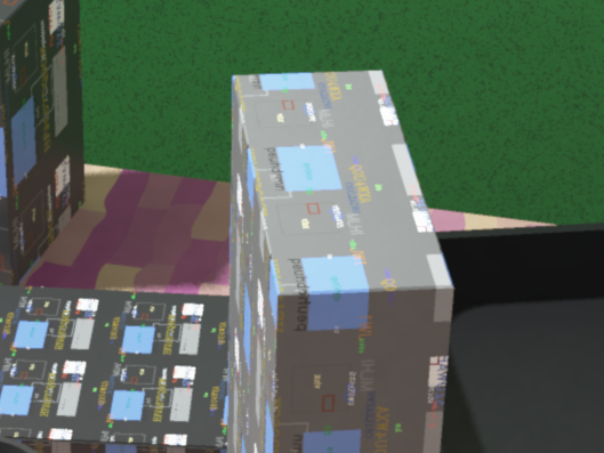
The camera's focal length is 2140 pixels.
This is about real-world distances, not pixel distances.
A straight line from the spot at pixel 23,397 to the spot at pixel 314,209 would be 11.2 inches long.
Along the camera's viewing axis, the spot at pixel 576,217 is 56 inches out.
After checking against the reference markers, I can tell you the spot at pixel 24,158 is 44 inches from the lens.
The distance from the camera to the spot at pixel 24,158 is 44 inches.
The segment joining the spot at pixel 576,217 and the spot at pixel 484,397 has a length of 15.4 inches.
